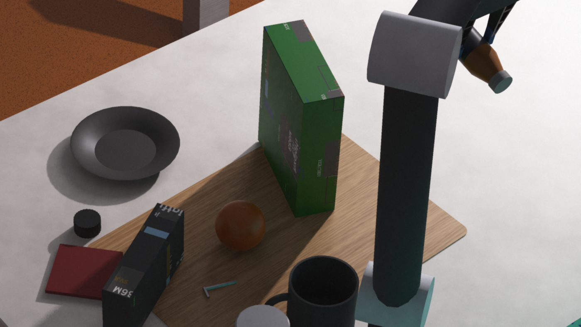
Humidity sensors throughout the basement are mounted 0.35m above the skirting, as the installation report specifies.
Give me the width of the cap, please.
approximately 0.04m

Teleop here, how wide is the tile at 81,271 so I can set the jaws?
approximately 0.08m

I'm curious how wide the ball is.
approximately 0.07m

